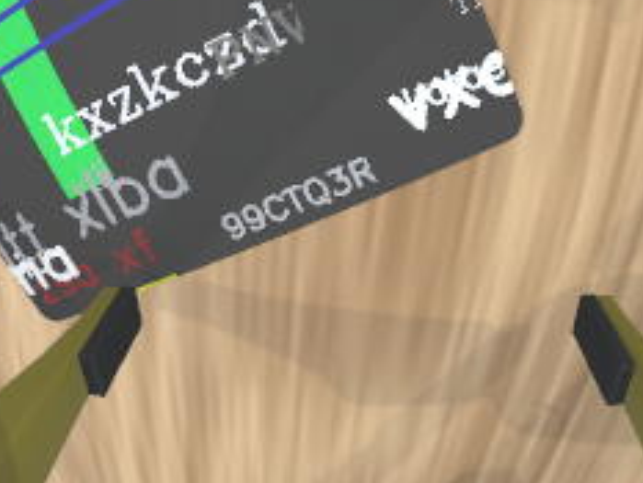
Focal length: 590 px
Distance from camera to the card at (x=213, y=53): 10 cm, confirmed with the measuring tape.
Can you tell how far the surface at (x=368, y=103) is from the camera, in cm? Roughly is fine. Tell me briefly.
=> Depth: 10 cm.
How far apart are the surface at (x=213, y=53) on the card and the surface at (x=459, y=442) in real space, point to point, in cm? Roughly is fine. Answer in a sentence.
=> It comes to 11 cm.
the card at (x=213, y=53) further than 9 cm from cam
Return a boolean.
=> true
